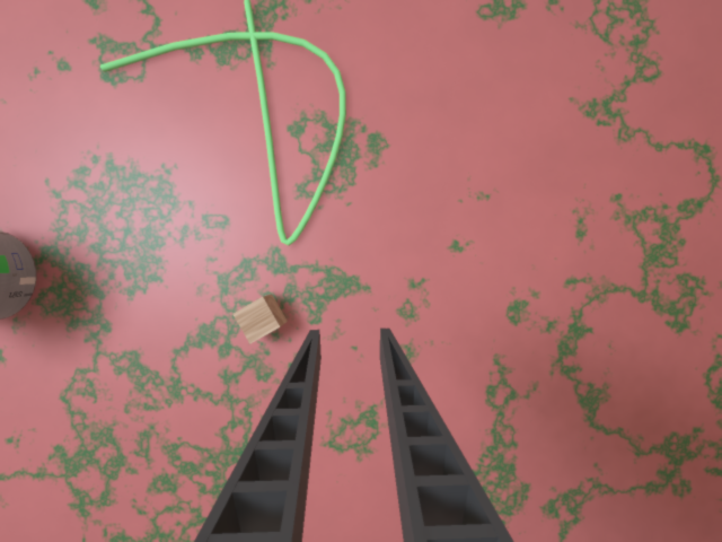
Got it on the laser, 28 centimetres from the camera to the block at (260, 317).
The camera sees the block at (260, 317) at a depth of 28 centimetres.
